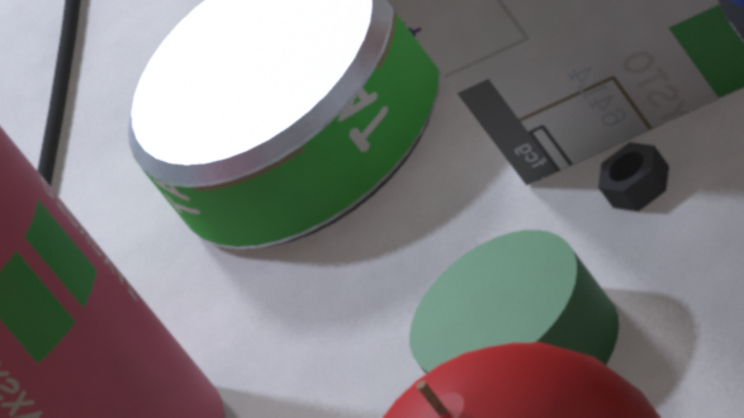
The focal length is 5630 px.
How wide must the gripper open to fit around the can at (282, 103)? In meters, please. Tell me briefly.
The span of the can at (282, 103) from edge to edge is 0.08 m.
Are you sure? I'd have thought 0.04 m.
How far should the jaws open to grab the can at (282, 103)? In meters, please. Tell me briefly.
The true width of the can at (282, 103) is 0.08 m.
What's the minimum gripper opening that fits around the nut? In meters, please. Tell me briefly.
The nut measures 0.02 m across.
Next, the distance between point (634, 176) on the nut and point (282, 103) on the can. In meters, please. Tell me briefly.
Going straight from point (634, 176) on the nut to point (282, 103) on the can covers 0.11 m.
